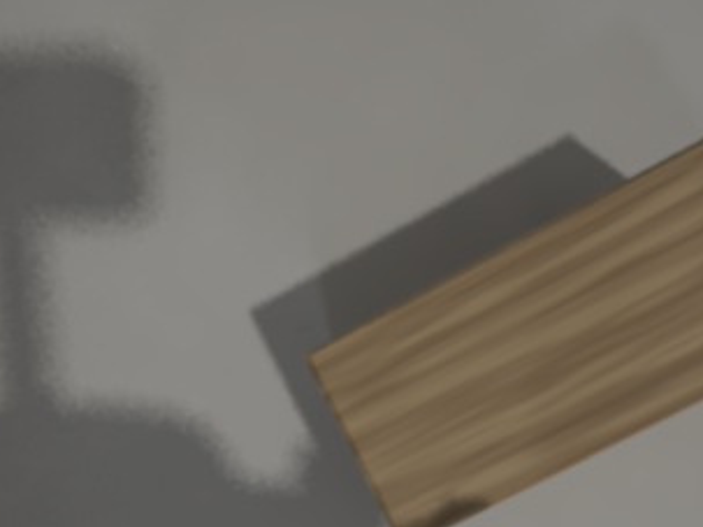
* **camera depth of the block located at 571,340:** 0.16 m
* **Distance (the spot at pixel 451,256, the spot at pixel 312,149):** 0.05 m
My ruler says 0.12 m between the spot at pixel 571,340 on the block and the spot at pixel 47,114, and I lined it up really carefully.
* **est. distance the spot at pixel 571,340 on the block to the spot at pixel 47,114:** 0.12 m
